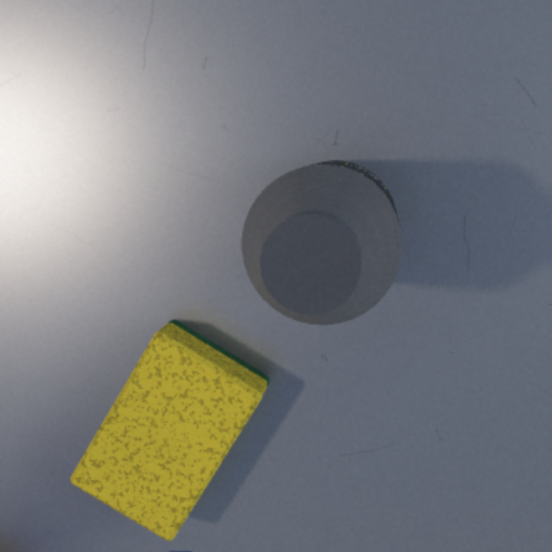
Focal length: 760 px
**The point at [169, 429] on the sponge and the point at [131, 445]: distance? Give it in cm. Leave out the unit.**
2

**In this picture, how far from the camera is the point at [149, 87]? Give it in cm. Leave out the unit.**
35.6

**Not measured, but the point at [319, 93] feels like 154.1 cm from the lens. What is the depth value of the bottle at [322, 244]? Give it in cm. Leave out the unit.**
22.1

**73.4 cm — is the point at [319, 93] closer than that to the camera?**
Yes.

